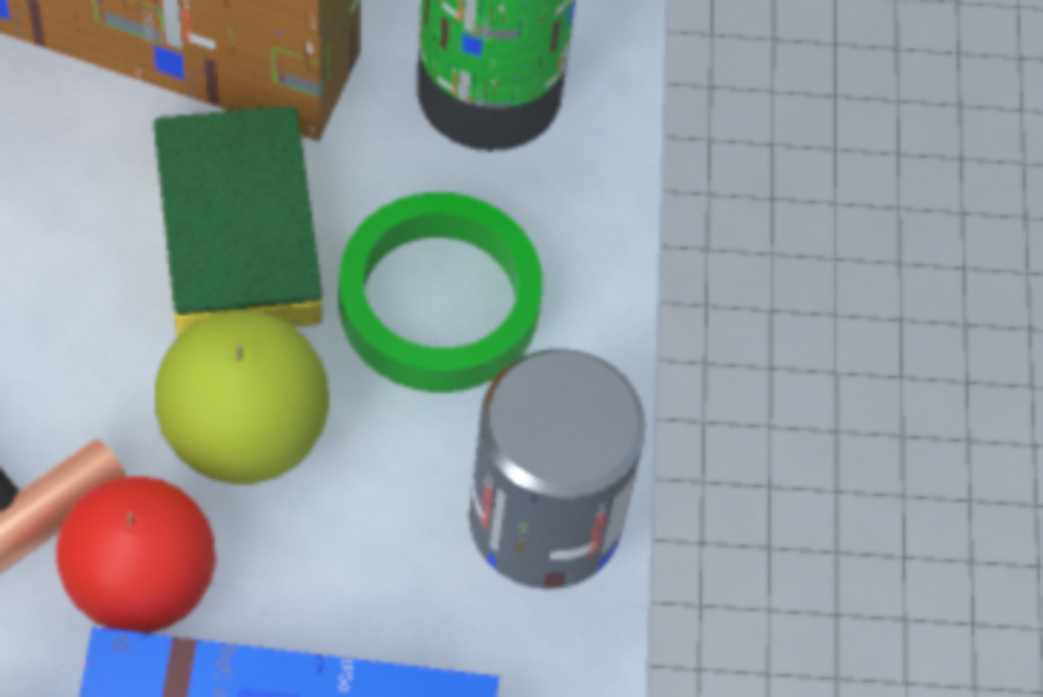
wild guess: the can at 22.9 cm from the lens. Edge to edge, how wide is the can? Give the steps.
Distance from the camera ≈ 118.8 cm
Endpoints: (476, 455), (631, 481)
Apparent size = √((631 - 476)² + (481 - 455)²) = 157 px
Focal length ≈ 2680 px
Actual size = distance from the camera · apparent size / focal length = 118.8 · 157 / 2680 = 7.0 cm
